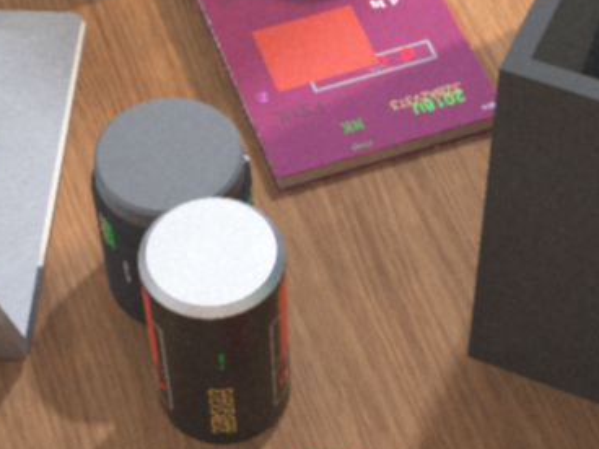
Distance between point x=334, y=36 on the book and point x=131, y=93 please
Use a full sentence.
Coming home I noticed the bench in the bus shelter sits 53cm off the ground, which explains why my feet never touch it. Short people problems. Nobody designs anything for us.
The direct distance between point x=334, y=36 on the book and point x=131, y=93 works out to 11.9cm.

